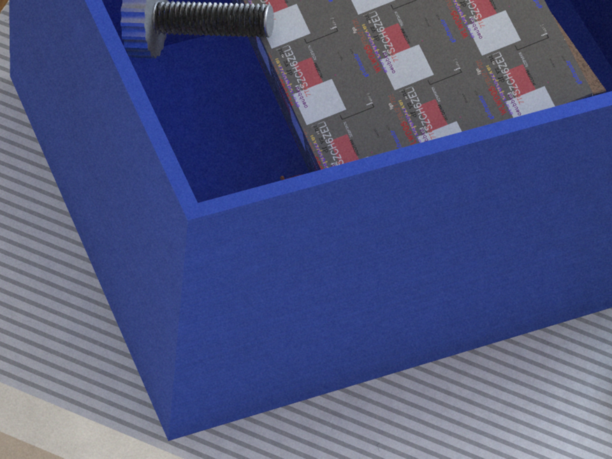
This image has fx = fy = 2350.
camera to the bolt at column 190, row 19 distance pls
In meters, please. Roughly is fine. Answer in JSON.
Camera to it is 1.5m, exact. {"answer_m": 1.5}
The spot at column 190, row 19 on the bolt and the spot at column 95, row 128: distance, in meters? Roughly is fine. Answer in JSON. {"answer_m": 0.1}
